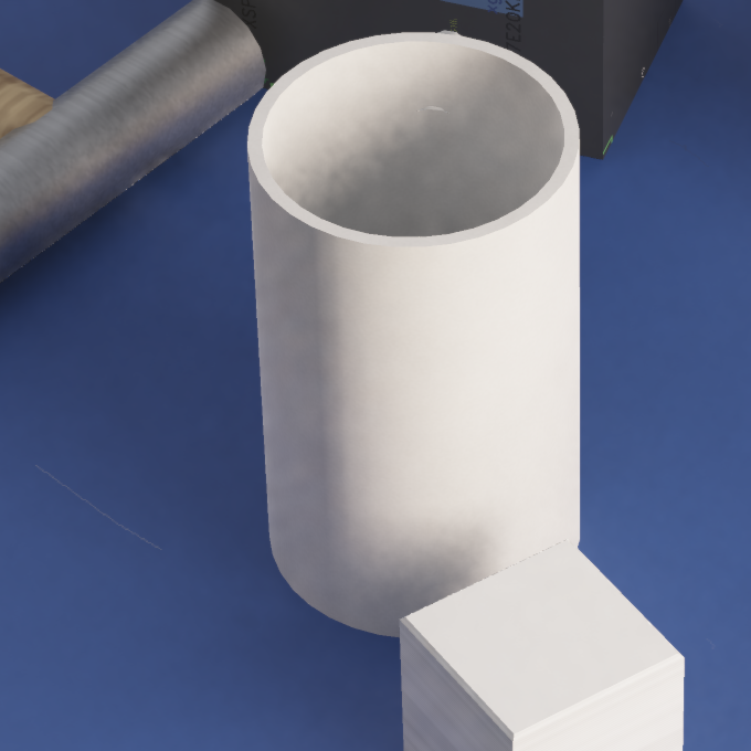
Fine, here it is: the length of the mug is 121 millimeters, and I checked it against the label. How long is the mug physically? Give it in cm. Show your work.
Actual span ≈ 12.1 cm, as given
There's nothing to calculate: the length is 12.1 cm.
